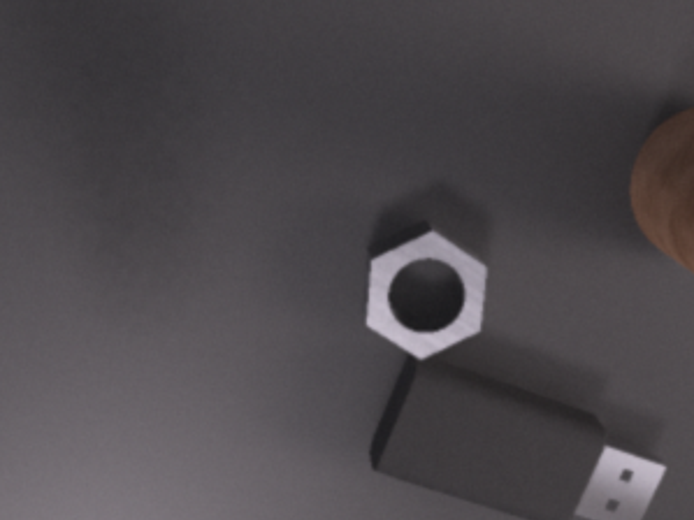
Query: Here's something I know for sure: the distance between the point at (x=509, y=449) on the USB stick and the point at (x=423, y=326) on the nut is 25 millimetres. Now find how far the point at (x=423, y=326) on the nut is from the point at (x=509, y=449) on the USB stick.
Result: 25 millimetres
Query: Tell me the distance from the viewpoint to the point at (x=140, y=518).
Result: 196 millimetres
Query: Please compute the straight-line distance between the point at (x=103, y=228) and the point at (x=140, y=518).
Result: 50 millimetres
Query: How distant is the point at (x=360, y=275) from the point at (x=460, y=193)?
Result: 21 millimetres
